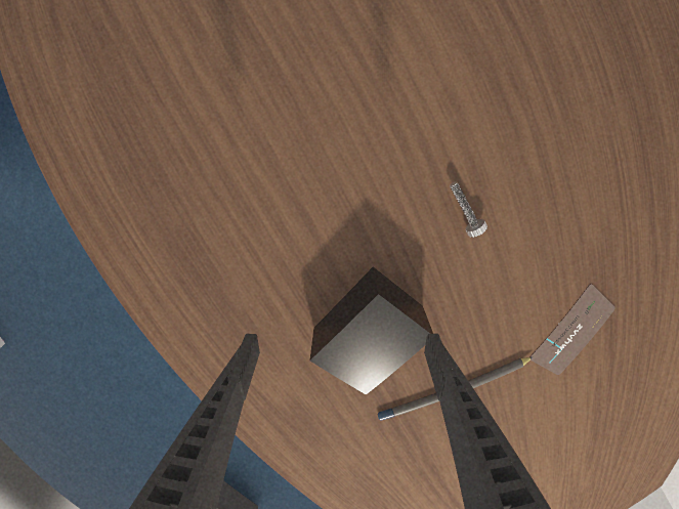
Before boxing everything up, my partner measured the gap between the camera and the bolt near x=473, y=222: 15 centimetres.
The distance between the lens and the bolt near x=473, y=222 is 15 centimetres.
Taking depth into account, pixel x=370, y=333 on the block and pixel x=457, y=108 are 11 centimetres apart.
